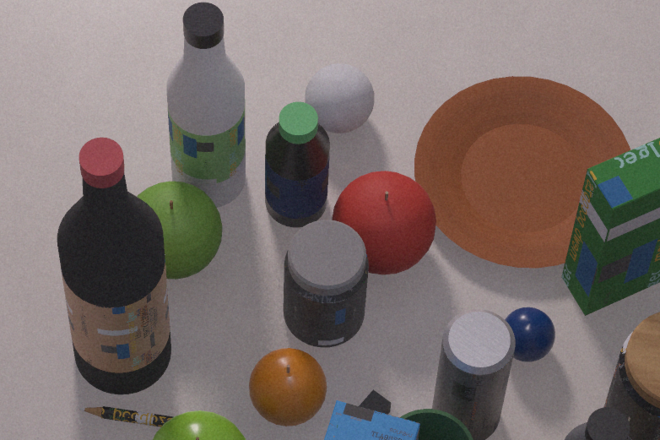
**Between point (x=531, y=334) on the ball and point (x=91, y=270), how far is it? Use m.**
0.36 m

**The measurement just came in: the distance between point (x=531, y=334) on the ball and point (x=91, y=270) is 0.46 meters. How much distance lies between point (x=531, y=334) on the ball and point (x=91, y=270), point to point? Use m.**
0.46 m

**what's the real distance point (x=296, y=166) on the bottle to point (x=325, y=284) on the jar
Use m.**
0.14 m

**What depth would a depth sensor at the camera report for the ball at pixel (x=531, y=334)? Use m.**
2.37 m

